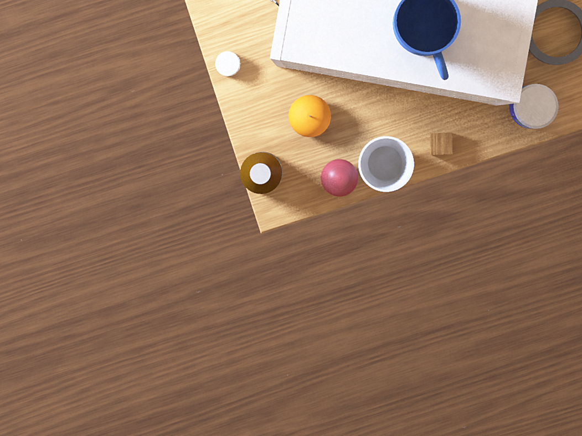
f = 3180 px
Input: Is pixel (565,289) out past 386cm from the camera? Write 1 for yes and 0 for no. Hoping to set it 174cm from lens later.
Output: 1
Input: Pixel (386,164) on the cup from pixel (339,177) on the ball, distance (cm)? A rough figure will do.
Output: 9cm
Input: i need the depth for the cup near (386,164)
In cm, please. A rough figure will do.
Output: 479cm
